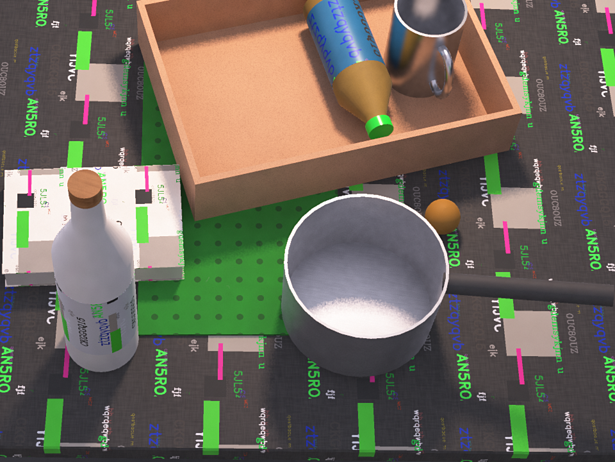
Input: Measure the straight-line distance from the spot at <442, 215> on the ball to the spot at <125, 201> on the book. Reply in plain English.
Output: Straight-line distance, the spot at <442, 215> on the ball to the spot at <125, 201> on the book: 0.35 metres.
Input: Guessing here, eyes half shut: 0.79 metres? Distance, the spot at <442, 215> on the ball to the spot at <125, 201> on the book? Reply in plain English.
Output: The straight-line distance between the spot at <442, 215> on the ball and the spot at <125, 201> on the book is 0.35 metres.
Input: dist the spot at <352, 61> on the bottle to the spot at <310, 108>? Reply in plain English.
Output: The segment joining the spot at <352, 61> on the bottle and the spot at <310, 108> has a length of 0.08 metres.
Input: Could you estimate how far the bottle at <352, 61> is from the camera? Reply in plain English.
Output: The bottle at <352, 61> sits 1.59 metres from the camera.
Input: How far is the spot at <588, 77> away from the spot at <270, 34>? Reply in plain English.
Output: The Euclidean distance from the spot at <588, 77> to the spot at <270, 34> measures 0.39 metres.
